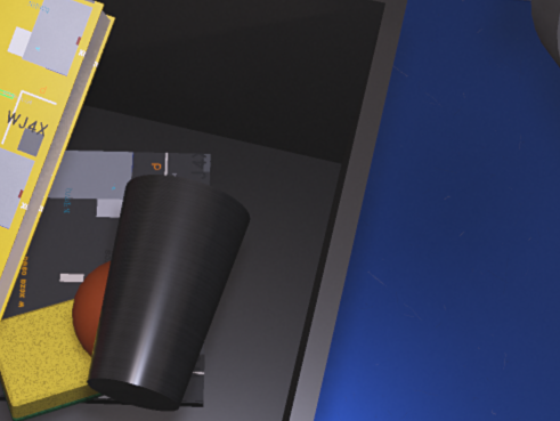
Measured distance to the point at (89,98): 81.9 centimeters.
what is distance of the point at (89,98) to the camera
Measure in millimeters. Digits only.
819
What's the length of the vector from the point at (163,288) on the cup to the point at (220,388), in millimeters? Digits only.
176
